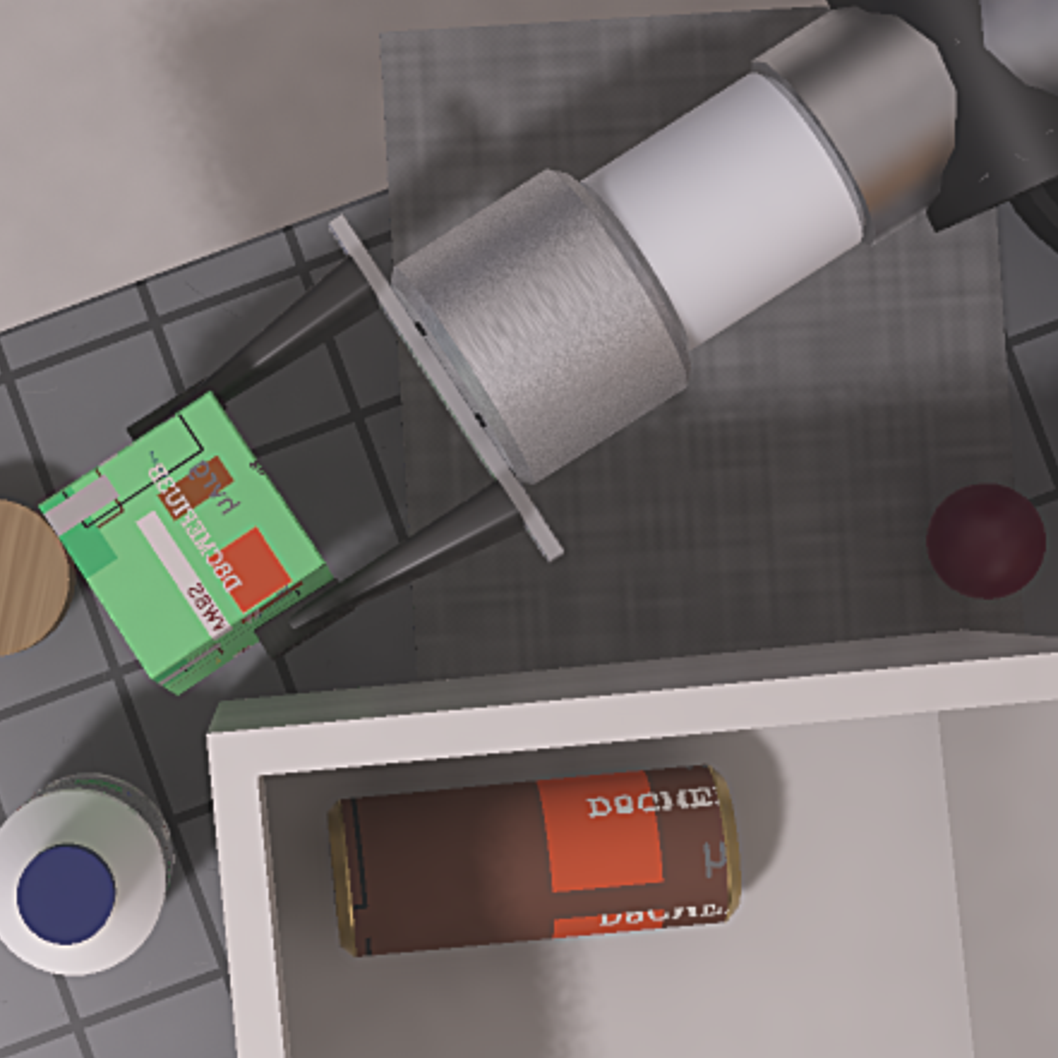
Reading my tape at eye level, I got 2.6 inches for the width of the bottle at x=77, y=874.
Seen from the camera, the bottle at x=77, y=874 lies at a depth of 36.7 inches.
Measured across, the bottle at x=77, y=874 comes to 2.6 inches.
